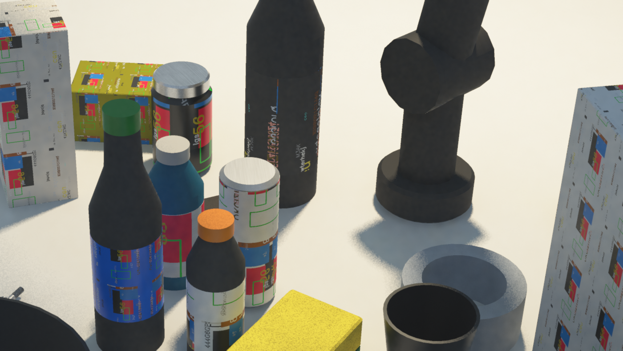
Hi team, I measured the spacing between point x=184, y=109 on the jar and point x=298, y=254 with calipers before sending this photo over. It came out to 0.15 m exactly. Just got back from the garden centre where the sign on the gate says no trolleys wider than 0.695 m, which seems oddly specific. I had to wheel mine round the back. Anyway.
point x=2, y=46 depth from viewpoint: 0.936 m
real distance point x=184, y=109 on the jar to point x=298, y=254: 0.15 m
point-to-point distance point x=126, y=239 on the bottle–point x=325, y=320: 0.147 m
